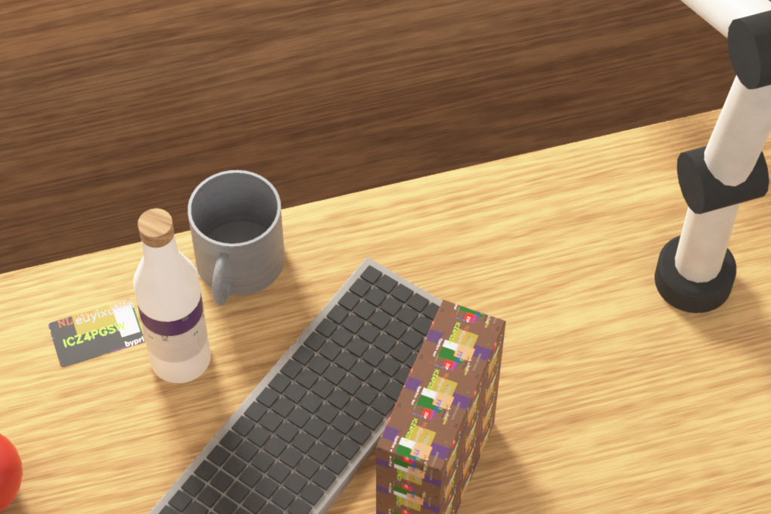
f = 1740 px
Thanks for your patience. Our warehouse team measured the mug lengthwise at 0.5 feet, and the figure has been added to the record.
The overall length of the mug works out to 0.5 feet.
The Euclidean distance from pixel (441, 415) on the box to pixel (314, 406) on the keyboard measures 0.9 feet.
